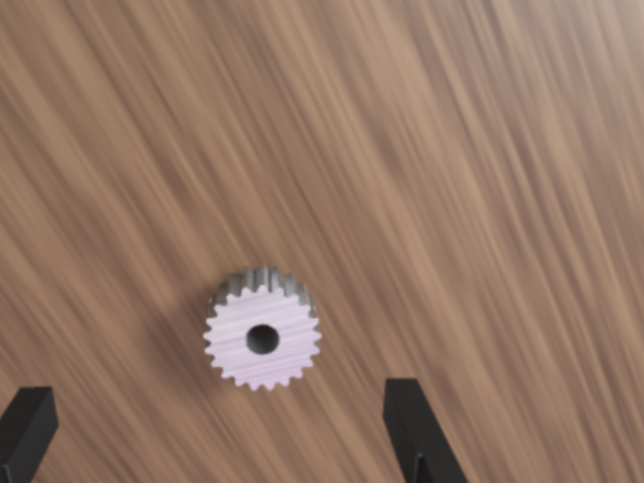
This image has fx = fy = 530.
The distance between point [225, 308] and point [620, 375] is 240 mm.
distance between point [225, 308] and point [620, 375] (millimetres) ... 240
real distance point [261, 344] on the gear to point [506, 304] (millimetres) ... 140
